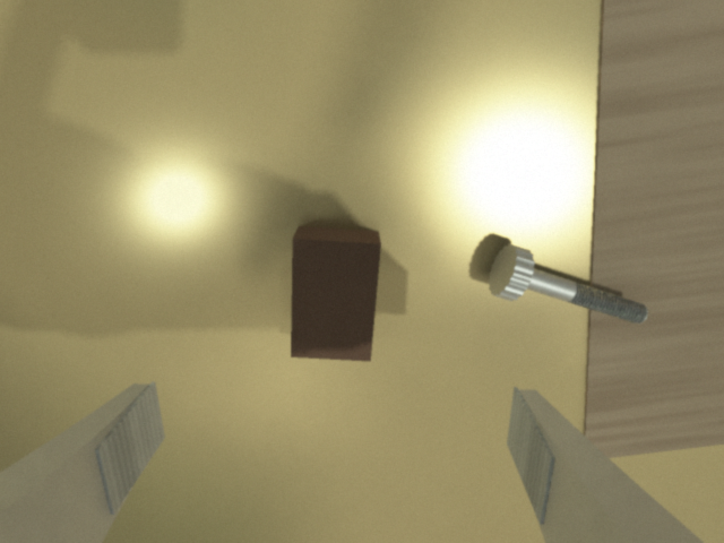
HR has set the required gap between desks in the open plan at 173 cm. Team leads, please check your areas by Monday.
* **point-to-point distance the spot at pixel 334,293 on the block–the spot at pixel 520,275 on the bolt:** 6 cm
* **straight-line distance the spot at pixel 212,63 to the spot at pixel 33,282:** 11 cm
